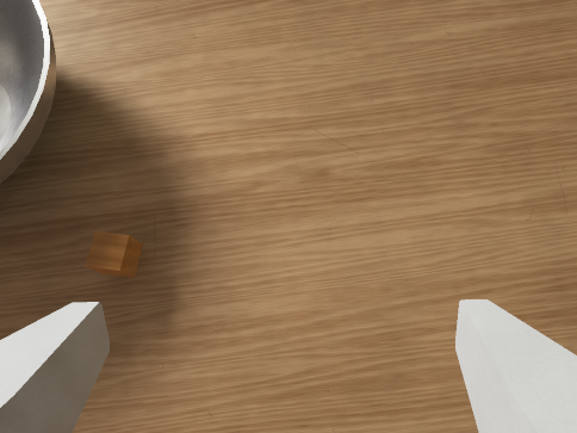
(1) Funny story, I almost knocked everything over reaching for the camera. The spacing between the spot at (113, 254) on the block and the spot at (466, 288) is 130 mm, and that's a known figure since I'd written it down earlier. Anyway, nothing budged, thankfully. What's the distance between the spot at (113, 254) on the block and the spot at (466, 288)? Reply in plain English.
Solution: Straight line: 130 mm.
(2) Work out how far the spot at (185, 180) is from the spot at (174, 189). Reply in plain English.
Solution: 5 mm
